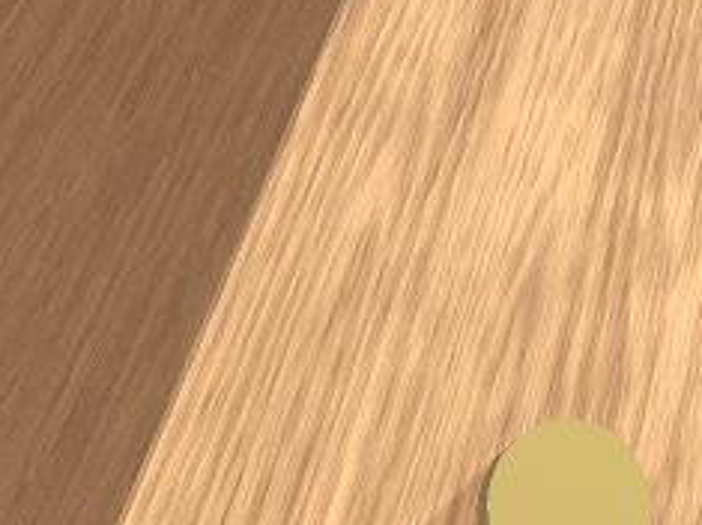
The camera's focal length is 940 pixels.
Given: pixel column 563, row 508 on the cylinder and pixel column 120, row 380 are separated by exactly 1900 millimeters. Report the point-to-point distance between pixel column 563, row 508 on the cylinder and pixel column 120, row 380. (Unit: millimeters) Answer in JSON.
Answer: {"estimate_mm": 1900}
